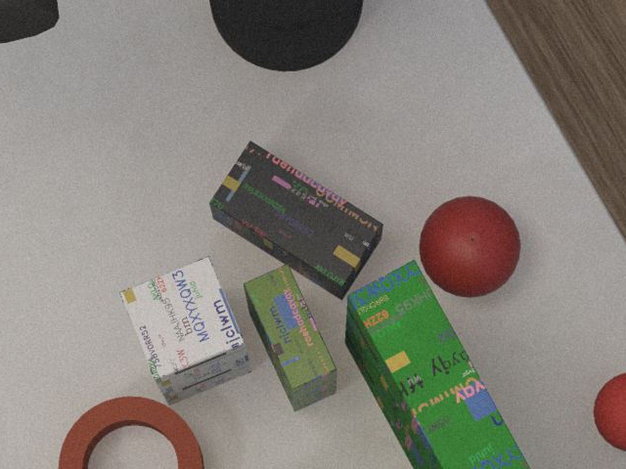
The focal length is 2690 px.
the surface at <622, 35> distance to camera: 2.98 m
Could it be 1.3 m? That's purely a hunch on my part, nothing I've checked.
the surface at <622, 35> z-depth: 2.98 m
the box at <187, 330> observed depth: 2.01 m
